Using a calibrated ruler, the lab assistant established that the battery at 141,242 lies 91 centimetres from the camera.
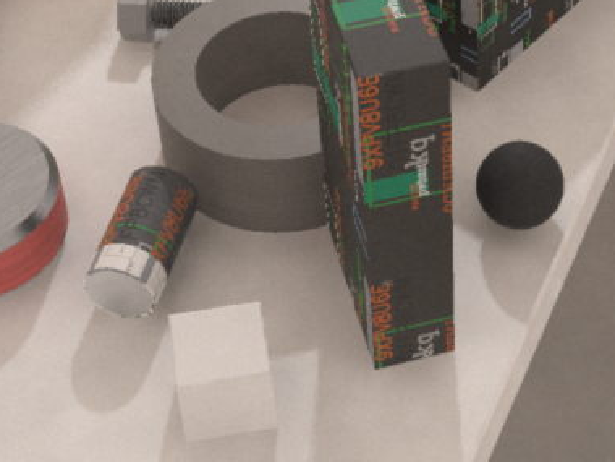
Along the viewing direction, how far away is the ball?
93 centimetres
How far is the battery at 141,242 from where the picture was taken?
91 centimetres
